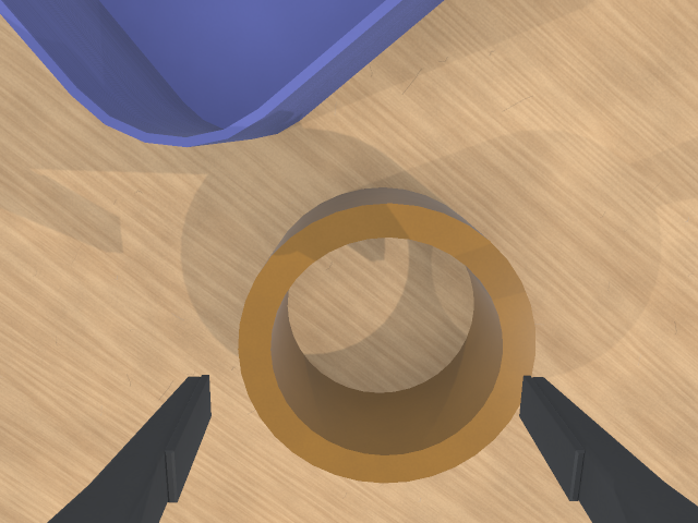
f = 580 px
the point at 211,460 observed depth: 25 cm
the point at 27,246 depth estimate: 23 cm
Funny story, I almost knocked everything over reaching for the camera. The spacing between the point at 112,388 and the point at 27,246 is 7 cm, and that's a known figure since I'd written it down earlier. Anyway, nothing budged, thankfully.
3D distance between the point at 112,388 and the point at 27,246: 7 cm
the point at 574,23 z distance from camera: 22 cm
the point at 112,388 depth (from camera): 26 cm
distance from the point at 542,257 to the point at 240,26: 15 cm
